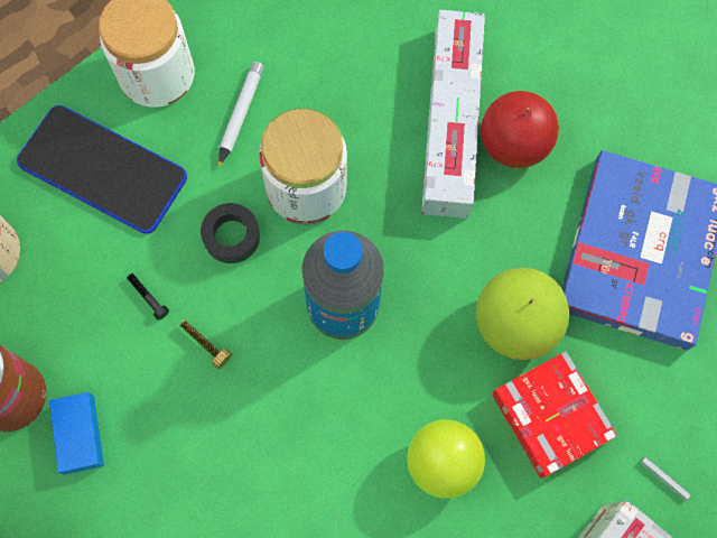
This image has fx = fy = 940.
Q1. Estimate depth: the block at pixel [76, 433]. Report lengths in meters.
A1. Seen from the camera, the block at pixel [76, 433] lies at a depth of 0.828 metres.

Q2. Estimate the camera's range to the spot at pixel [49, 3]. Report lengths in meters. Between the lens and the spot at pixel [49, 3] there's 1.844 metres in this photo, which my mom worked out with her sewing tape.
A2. The distance from the camera to the spot at pixel [49, 3] is 1.844 metres.

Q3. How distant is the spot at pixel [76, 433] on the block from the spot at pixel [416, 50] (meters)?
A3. The distance from the spot at pixel [76, 433] on the block to the spot at pixel [416, 50] is 0.499 metres.

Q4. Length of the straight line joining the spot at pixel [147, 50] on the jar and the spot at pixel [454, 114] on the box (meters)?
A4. Straight-line distance, the spot at pixel [147, 50] on the jar to the spot at pixel [454, 114] on the box: 0.291 metres.

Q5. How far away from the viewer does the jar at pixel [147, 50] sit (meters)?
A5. In camera coordinates, the jar at pixel [147, 50] has a depth of 0.851 metres.

